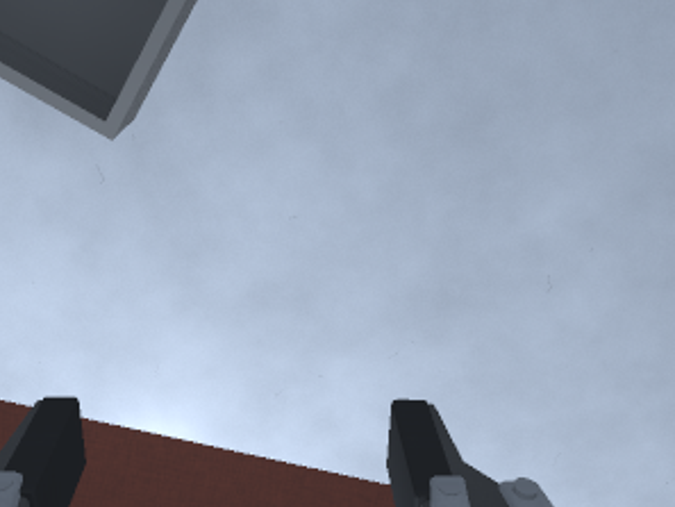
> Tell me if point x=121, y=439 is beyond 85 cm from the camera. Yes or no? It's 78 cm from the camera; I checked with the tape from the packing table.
no
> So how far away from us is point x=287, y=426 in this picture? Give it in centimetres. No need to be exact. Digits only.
22
